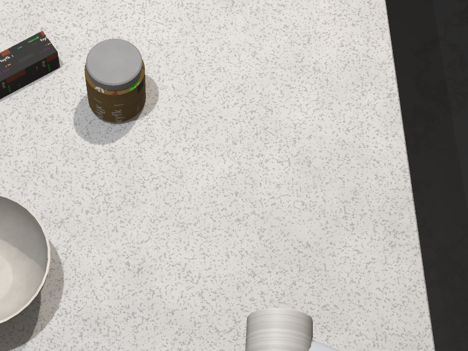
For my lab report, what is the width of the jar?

0.08m

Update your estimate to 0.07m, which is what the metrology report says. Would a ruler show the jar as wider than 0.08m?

no

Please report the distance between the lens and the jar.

1.16m

